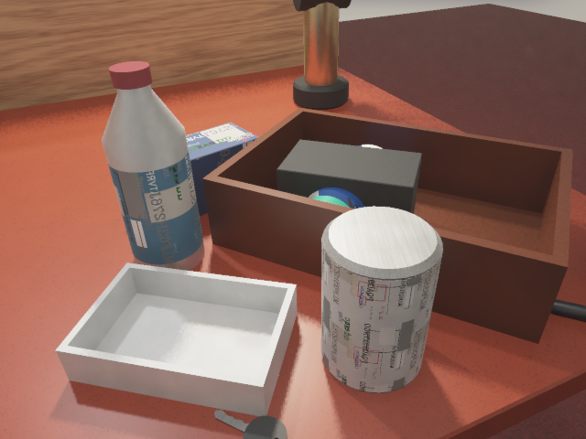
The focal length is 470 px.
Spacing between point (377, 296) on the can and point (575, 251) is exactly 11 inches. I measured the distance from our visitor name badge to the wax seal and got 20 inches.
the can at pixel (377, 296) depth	10 inches.
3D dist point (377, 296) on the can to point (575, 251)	11 inches.
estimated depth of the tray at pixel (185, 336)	14 inches.
